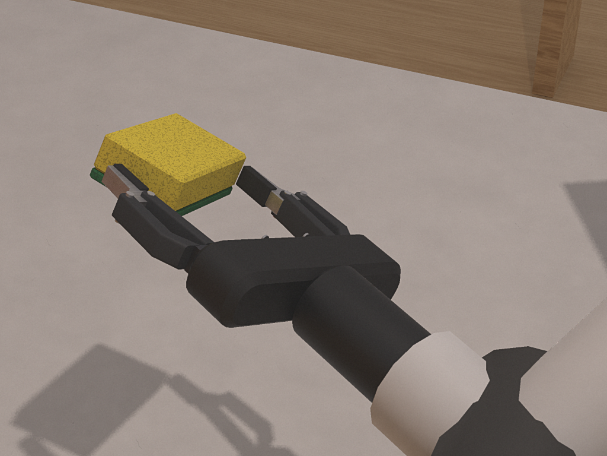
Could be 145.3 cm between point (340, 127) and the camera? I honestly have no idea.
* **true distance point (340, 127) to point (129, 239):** 26.2 cm
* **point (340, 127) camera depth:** 129.8 cm
